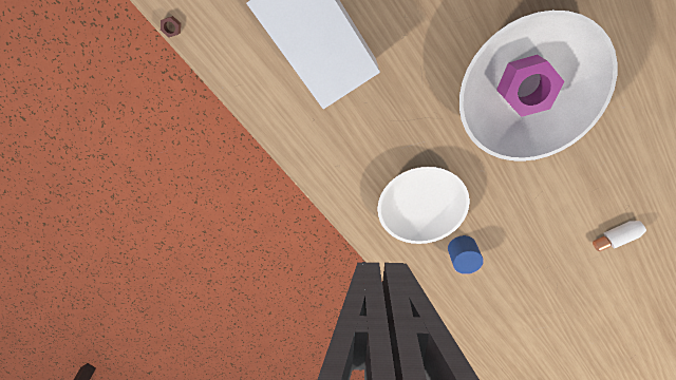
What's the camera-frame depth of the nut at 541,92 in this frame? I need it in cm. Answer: The depth is 34 centimetres.
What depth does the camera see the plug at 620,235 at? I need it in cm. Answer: 41.1 centimetres or so.
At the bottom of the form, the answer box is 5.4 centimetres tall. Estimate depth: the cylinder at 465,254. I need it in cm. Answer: Its depth is about 40.9 centimetres.
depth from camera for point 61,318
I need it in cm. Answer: 157.5 centimetres or so.
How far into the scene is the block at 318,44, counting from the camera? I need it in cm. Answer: The block at 318,44 sits about 29.7 centimetres away.
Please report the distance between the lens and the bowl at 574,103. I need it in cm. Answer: It's about 34.5 centimetres away.
